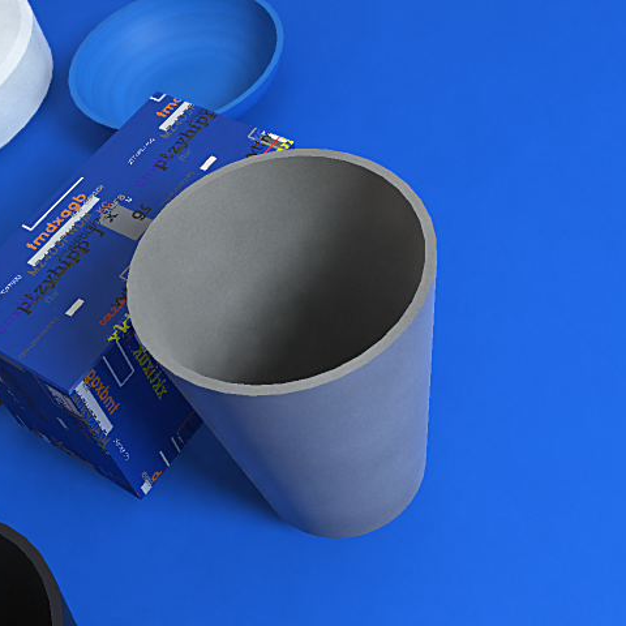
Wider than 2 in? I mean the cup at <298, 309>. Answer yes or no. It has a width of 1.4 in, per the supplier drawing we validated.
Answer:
no
